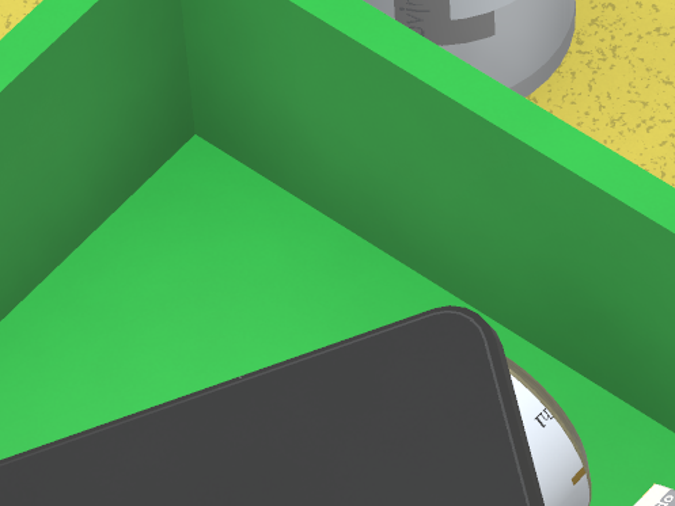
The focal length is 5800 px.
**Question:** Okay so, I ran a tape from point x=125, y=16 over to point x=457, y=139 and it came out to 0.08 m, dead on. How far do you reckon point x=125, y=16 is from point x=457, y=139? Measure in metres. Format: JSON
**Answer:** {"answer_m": 0.08}

